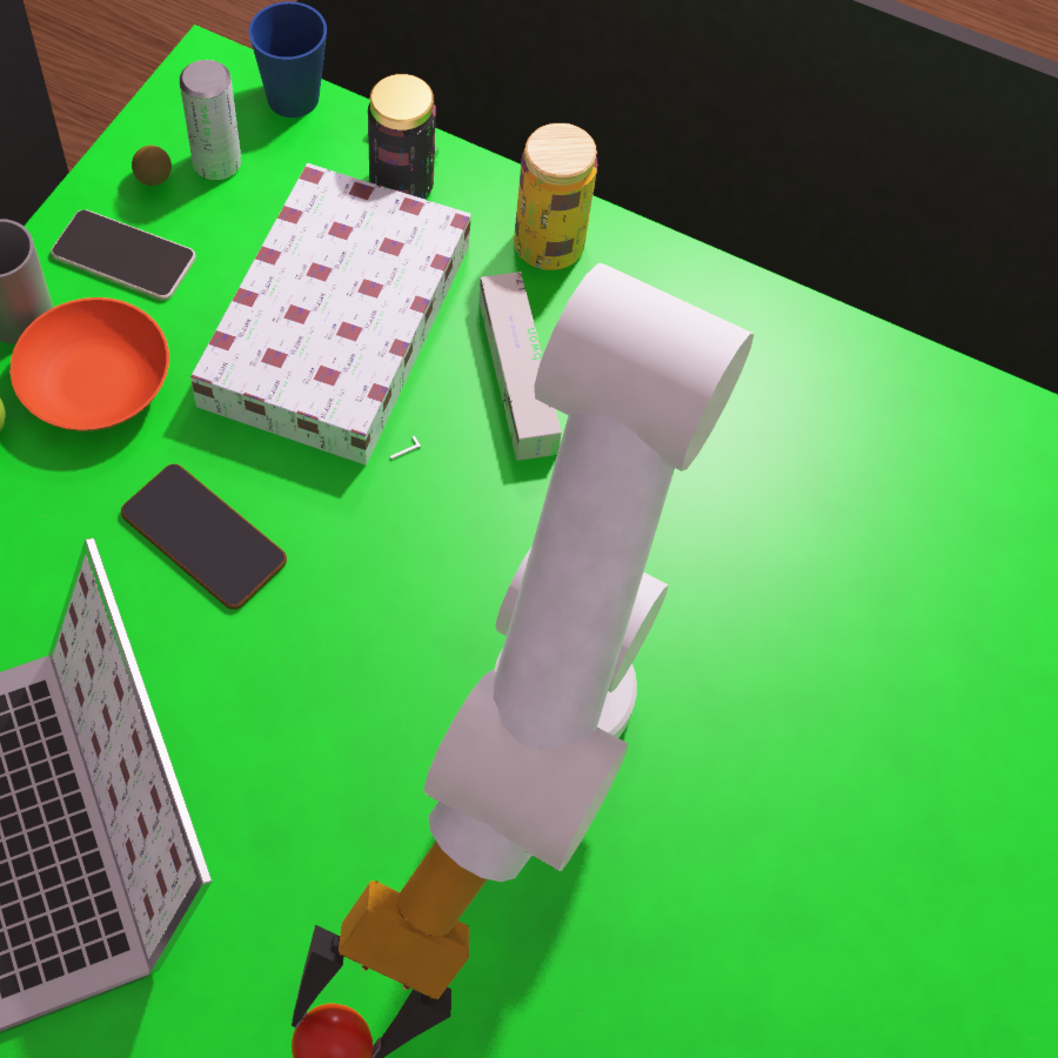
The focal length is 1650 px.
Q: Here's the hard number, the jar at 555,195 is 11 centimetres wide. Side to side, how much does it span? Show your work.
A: Real span = 11.0 cm (from the question)
Answer: 11.0 cm
